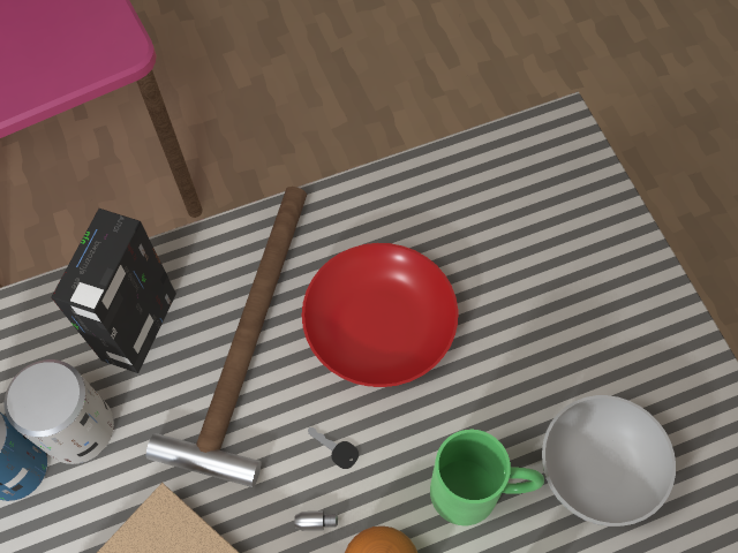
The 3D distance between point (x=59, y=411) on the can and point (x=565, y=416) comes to 480 millimeters.
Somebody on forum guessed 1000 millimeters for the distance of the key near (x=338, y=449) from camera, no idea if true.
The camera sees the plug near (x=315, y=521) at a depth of 898 millimeters.
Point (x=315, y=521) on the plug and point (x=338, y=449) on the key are 77 millimeters apart.
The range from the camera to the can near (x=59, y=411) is 852 millimeters.
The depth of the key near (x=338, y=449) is 942 millimeters.
